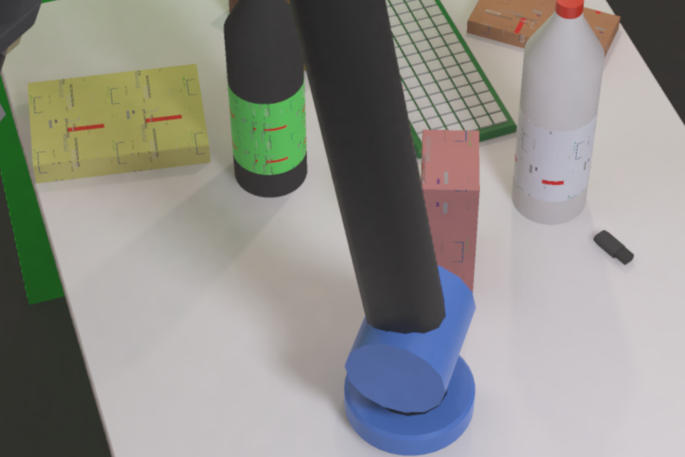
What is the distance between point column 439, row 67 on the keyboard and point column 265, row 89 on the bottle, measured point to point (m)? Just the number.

0.33

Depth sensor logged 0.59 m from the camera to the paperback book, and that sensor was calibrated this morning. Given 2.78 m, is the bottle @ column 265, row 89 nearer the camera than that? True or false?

true

